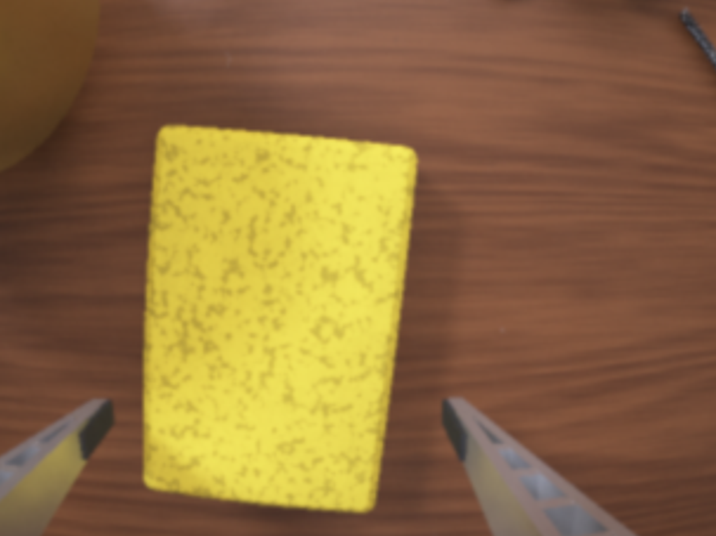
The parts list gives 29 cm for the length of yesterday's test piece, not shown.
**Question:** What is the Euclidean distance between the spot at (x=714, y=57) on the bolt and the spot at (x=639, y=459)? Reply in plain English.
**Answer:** Straight line: 12.1 cm.

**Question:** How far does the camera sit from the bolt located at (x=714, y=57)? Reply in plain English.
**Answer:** About 14.6 cm.

